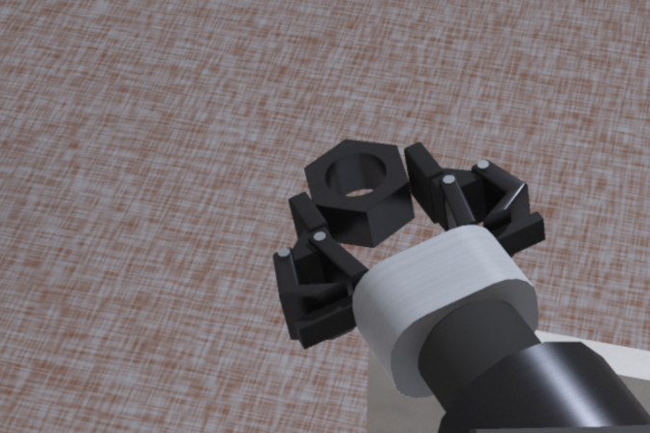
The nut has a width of 37 mm.
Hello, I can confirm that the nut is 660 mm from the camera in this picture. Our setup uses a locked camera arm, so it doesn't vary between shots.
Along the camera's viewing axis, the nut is 660 mm out.
